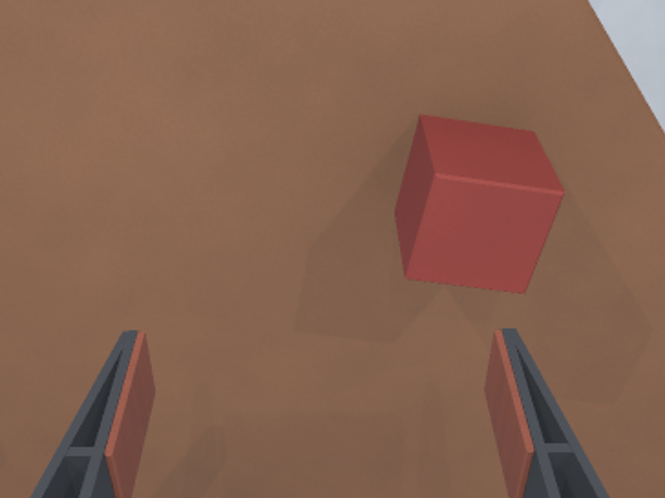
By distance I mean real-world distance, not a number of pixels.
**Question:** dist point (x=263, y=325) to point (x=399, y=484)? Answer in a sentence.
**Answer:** Measured point to point, point (x=263, y=325) and point (x=399, y=484) are 8.5 cm apart.

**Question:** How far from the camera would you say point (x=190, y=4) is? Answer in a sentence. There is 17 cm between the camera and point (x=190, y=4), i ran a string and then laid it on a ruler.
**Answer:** In camera coordinates, point (x=190, y=4) has a depth of 17 cm.

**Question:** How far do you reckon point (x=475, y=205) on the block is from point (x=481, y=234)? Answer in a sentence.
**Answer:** The distance from point (x=475, y=205) on the block to point (x=481, y=234) is 0.8 cm.

